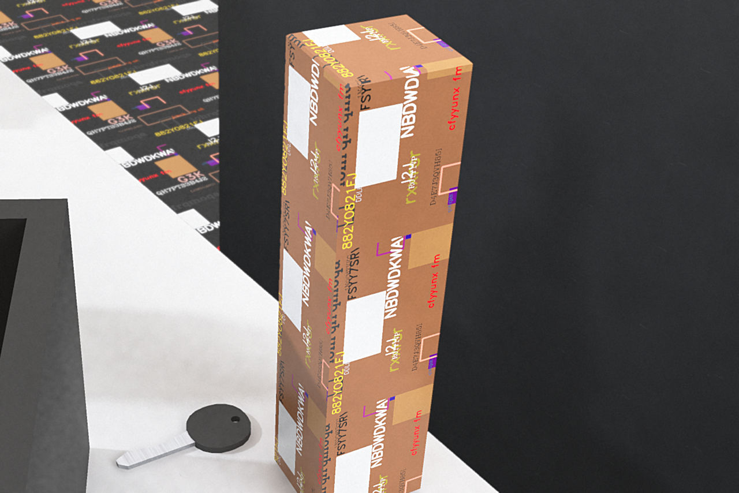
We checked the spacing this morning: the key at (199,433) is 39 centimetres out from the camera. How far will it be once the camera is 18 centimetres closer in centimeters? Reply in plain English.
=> It works out to 21 centimetres.
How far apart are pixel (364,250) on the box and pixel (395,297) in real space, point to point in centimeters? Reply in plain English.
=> 2.1 centimetres
